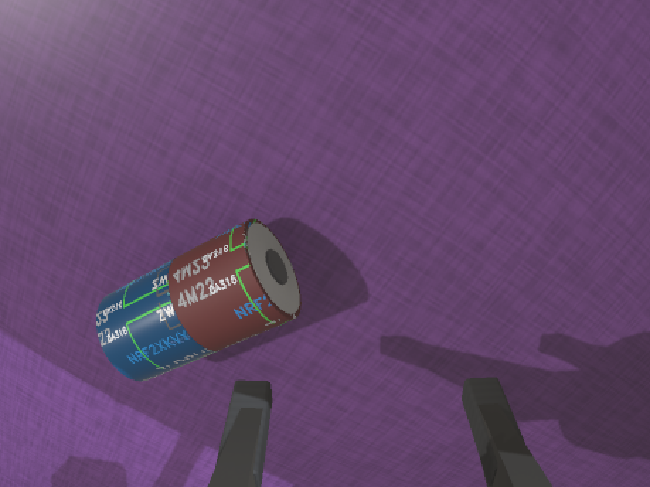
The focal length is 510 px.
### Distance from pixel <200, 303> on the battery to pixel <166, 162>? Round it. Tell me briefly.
It's about 2 in.

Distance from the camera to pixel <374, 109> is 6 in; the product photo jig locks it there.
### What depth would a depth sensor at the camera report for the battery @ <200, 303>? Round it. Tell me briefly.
The camera is 6 in from the battery @ <200, 303>.

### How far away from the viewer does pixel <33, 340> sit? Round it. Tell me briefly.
Depth: 8 in.

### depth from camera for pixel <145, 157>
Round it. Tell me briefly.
6 in from the camera.

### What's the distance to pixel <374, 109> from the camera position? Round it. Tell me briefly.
I'll go with the given 6 in.

